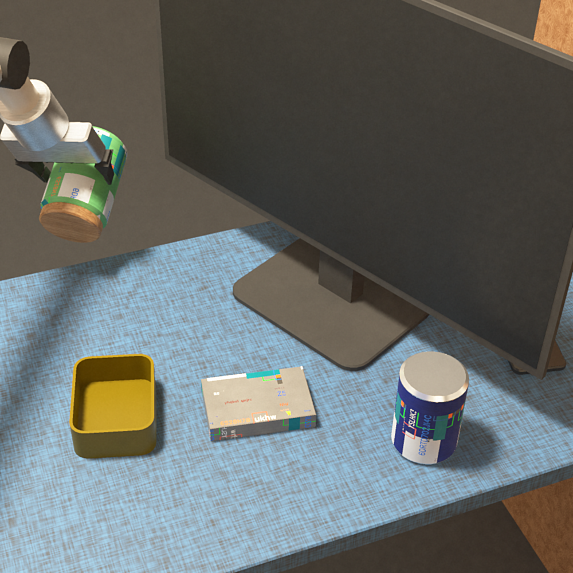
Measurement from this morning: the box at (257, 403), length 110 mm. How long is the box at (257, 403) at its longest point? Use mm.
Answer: 110
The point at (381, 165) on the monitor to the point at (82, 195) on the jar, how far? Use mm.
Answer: 352
